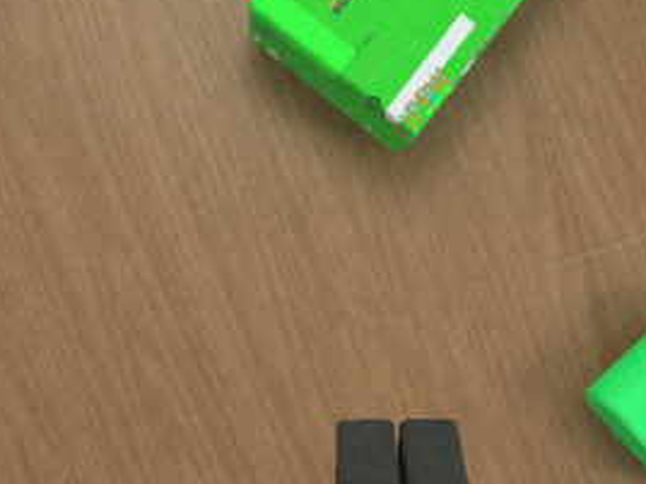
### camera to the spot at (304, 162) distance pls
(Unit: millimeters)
Maybe 292 mm.

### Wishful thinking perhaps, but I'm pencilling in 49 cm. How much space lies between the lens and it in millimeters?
Around 292 mm.

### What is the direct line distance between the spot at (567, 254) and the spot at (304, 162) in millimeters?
~83 mm

